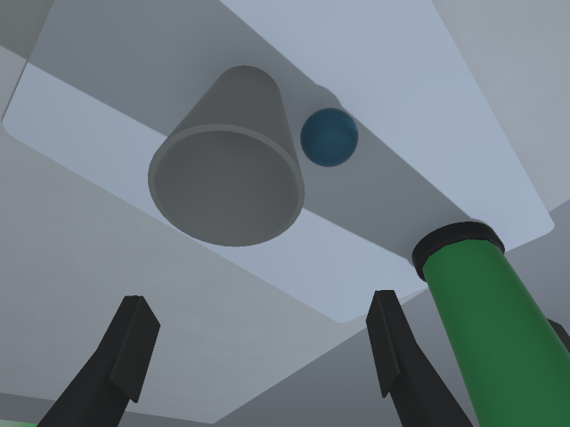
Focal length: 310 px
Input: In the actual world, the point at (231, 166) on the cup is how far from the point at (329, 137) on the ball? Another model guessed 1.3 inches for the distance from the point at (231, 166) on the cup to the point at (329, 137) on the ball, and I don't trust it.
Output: roughly 2.8 inches
